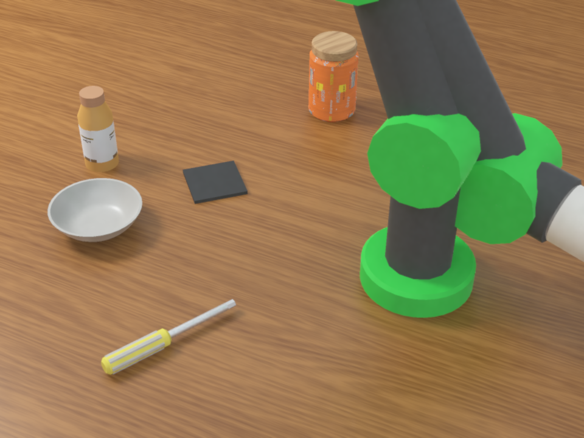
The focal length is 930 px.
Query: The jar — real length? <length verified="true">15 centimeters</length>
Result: 15 centimeters
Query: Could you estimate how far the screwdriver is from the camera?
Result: 116.6 centimeters
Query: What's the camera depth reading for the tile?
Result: 144.5 centimeters
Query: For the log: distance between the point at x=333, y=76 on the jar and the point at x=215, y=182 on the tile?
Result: 26.7 centimeters
